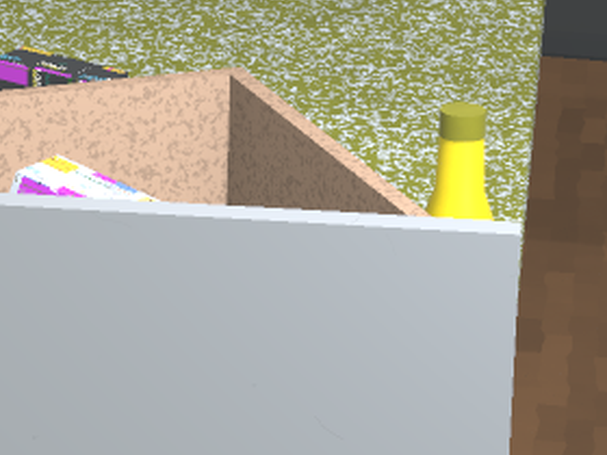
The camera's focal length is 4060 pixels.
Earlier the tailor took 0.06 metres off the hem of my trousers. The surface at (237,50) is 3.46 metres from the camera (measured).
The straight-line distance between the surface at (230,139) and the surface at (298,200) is 0.12 metres.
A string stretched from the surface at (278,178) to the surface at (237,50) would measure 0.69 metres.
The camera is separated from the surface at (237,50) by 3.46 metres.
